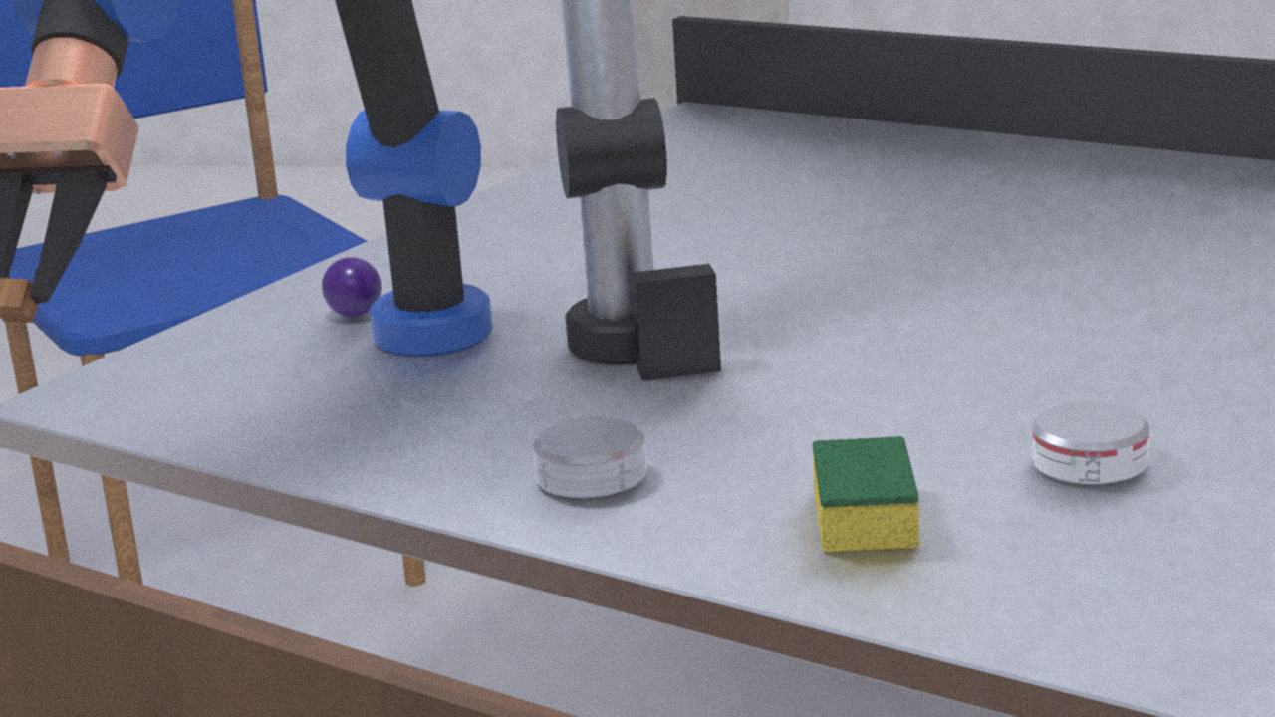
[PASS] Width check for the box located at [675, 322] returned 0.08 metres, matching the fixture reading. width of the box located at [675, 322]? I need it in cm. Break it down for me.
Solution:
True size = 8.0 cm, as given
So the width is 8.0 cm.
